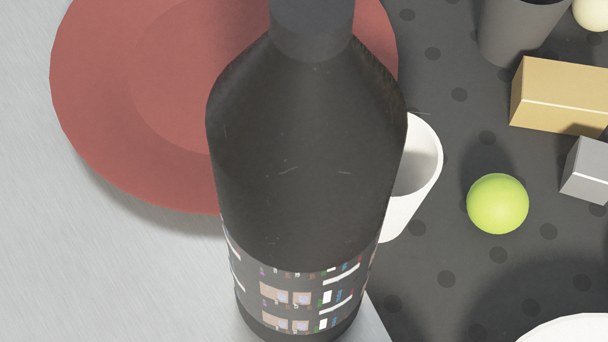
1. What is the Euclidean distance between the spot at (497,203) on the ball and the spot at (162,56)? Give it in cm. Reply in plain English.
Measured point to point, the spot at (497,203) on the ball and the spot at (162,56) are 28.2 cm apart.
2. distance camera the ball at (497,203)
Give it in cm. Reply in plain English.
The z-distance from the camera to the ball at (497,203) is 54.2 cm.
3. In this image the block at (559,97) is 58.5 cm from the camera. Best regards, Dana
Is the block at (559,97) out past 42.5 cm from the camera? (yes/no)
Yes.
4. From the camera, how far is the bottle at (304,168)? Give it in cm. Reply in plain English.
Along the camera's viewing axis, the bottle at (304,168) is 31.6 cm out.
